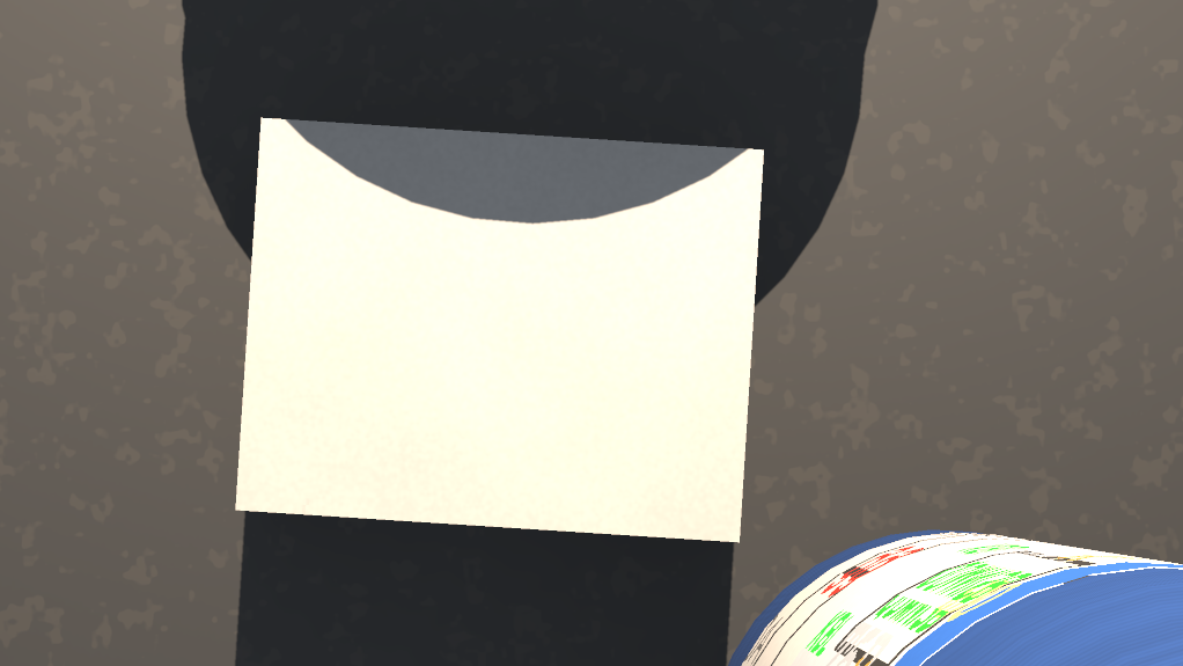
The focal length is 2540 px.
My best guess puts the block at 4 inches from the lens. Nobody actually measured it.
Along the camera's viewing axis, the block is 12 inches out.
